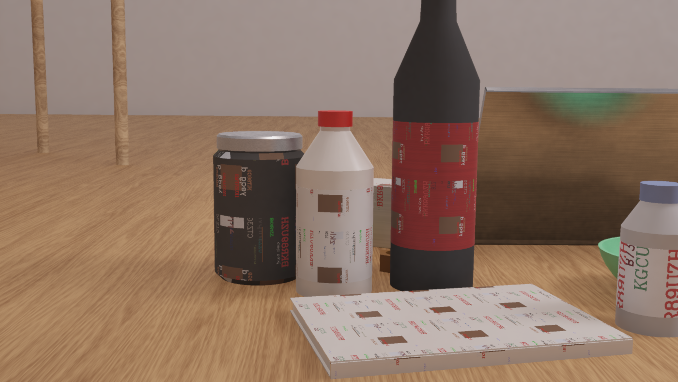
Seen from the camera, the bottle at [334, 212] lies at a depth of 641 mm.
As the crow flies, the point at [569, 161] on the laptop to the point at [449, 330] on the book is 331 mm.
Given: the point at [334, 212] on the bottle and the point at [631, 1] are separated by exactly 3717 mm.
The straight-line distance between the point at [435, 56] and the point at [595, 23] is 3568 mm.
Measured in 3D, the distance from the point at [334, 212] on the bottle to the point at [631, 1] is 3717 mm.
